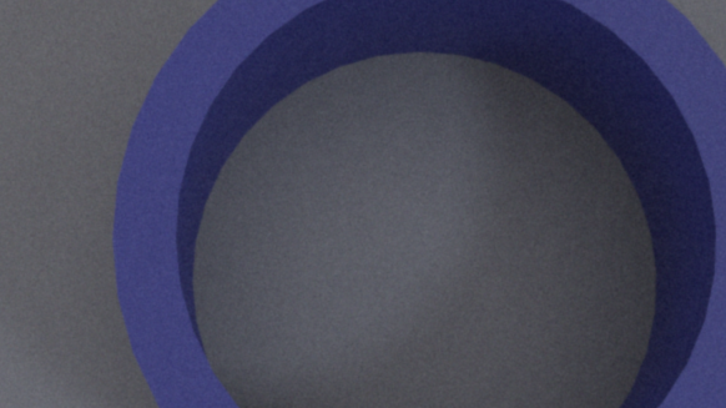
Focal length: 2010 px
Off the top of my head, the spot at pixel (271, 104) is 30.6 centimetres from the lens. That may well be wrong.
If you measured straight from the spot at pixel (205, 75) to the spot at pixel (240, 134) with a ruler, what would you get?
I'd say 4.3 centimetres.
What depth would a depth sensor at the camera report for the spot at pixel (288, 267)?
It's 33.1 centimetres away.
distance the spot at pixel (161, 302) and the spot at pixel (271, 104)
approx 6.1 centimetres
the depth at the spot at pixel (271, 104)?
Estimated at 33.2 centimetres.
